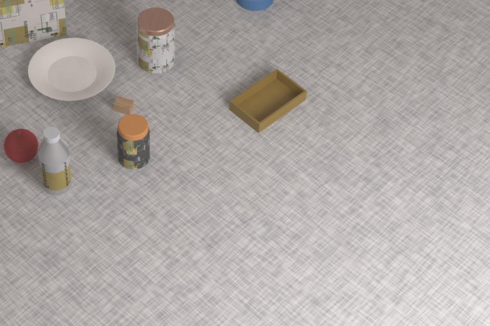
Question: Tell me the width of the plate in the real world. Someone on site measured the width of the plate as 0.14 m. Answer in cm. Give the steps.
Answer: True size ~ 14.0 cm, as given
No estimate is needed, so the answer is 14.0 cm.
